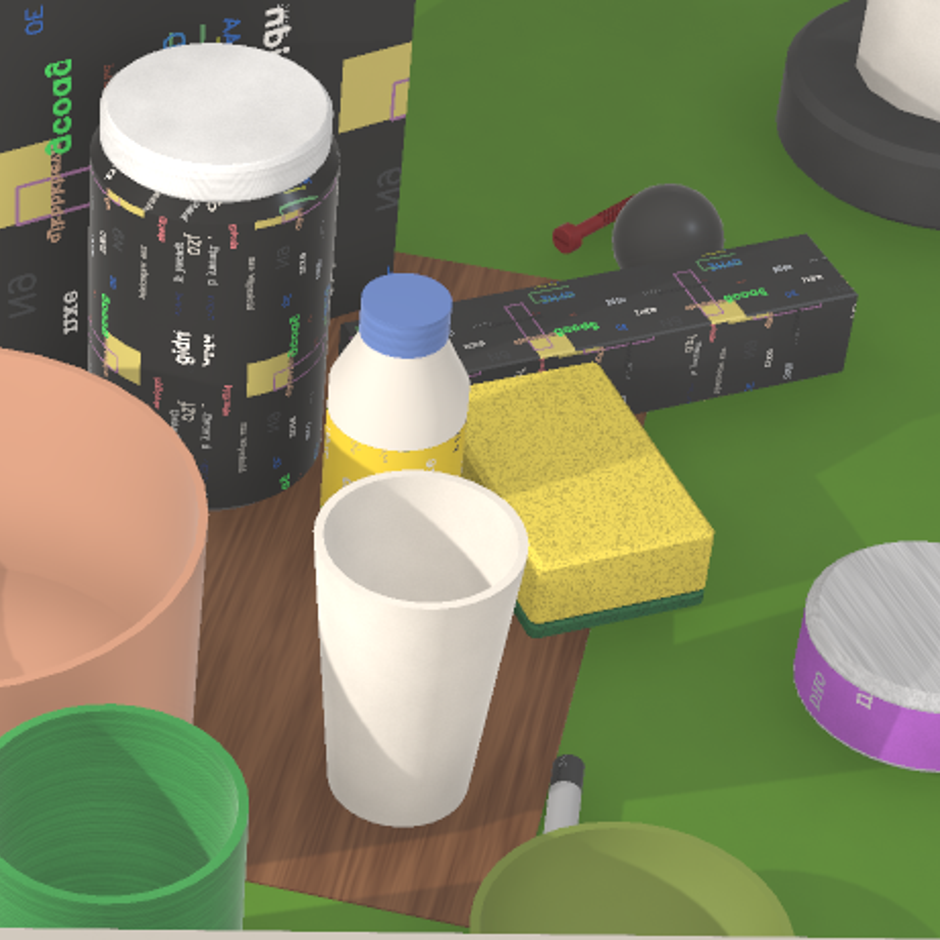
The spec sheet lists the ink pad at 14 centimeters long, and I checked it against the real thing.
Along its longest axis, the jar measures 16.3 centimeters.
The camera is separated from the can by 109.4 centimeters.
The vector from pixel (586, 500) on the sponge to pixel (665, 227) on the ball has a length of 16.6 centimeters.
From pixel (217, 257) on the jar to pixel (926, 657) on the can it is 26.8 centimeters.
